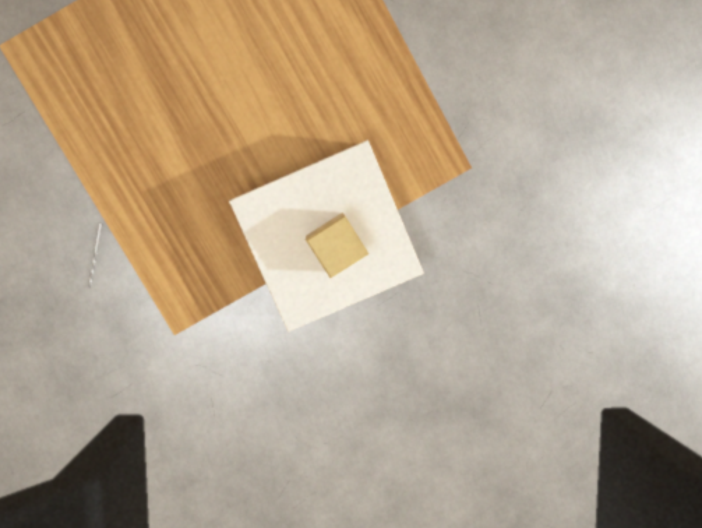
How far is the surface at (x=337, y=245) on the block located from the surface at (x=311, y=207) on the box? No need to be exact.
~0.04 m
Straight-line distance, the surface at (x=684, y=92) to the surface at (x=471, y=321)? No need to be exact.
~0.25 m
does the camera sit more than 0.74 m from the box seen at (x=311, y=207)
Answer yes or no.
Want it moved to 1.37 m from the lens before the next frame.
No
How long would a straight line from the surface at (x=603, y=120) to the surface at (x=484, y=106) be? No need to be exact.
~0.1 m
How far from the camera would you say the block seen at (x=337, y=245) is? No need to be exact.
~0.39 m
